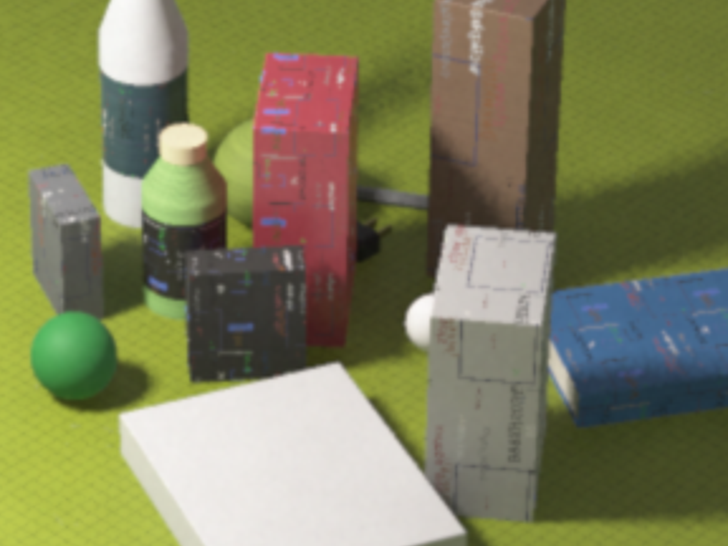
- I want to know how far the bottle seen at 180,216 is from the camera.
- 2.46 m
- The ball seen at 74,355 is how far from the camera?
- 2.39 m
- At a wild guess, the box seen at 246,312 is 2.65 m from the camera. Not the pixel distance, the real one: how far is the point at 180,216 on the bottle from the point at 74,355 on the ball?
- 0.13 m
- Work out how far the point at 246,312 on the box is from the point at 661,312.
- 0.28 m
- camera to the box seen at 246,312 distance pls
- 2.42 m
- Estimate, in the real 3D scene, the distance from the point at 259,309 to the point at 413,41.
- 0.46 m
